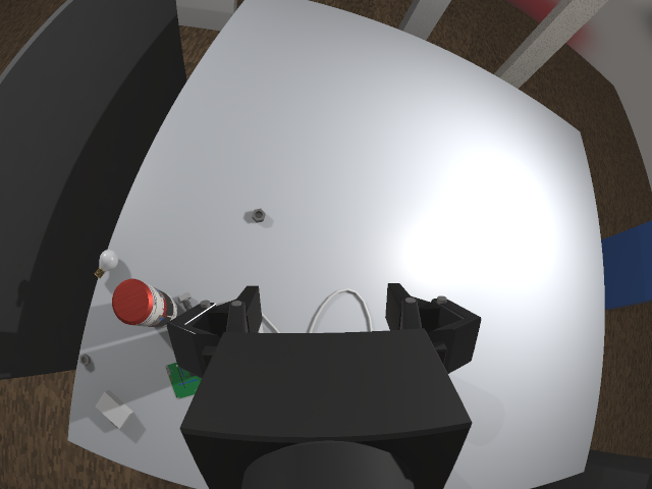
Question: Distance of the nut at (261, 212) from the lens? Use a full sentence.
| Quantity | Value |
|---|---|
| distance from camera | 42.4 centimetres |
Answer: Seen from the camera, the nut at (261, 212) lies at a depth of 42.4 centimetres.

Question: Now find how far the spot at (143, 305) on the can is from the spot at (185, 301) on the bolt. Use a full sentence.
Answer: The straight-line distance between the spot at (185, 301) on the bolt and the spot at (143, 305) on the can is 10.5 centimetres.

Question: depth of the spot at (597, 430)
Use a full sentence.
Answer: The spot at (597, 430) sits 129.9 centimetres from the camera.

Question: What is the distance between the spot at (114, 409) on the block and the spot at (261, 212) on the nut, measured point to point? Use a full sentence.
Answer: The segment joining the spot at (114, 409) on the block and the spot at (261, 212) on the nut has a length of 32.7 centimetres.

